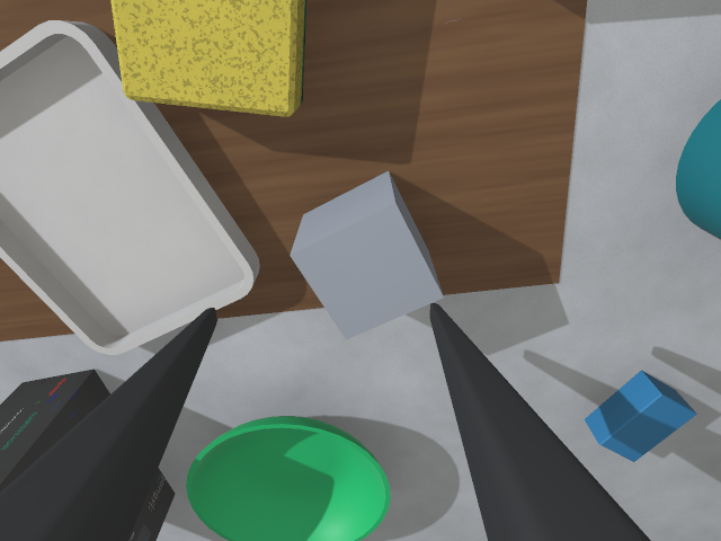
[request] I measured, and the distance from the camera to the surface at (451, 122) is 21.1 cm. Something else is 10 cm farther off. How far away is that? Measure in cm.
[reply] 31.1
